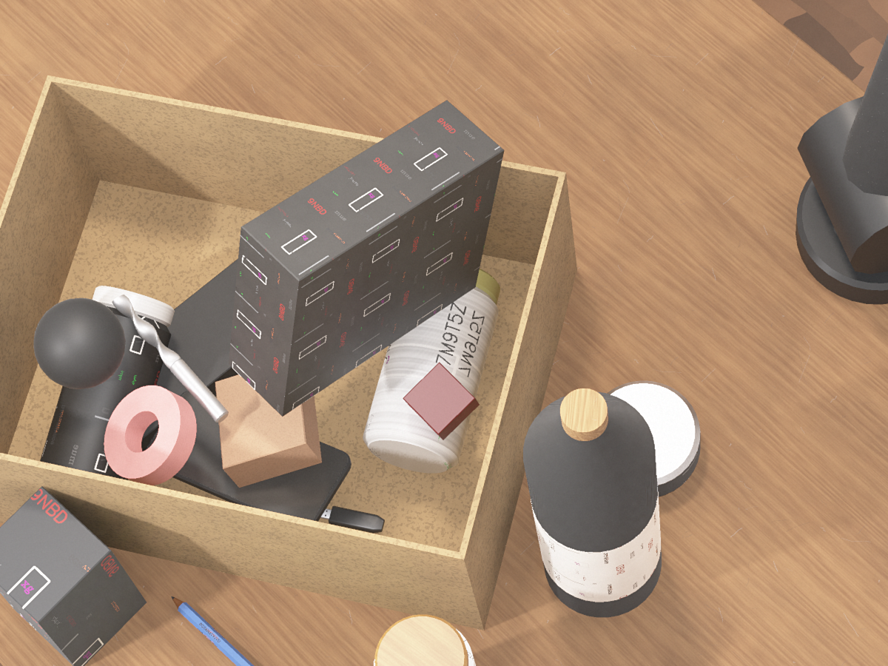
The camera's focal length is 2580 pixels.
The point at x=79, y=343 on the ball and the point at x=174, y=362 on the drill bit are 0.08 m apart.
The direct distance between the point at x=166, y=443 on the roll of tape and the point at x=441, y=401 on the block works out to 0.2 m.
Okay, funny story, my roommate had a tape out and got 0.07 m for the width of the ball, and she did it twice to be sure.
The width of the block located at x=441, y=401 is 0.04 m.
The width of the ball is 0.07 m.
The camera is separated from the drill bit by 2.03 m.
